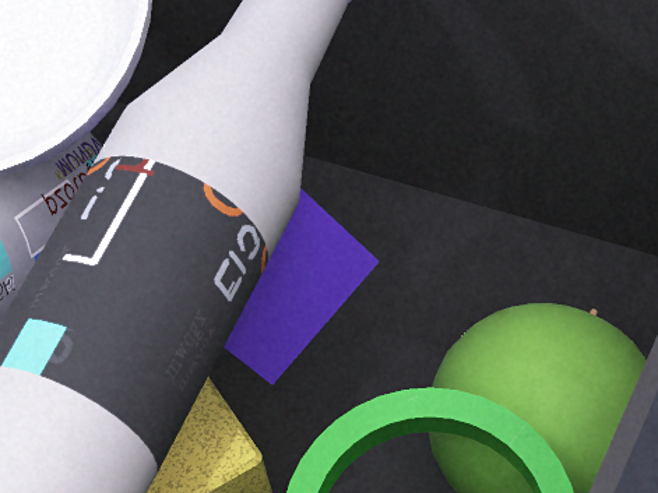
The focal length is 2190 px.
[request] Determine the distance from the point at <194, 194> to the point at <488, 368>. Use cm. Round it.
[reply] 15 centimeters.
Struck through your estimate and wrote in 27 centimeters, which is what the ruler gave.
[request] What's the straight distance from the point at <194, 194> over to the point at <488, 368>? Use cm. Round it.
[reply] 27 centimeters.
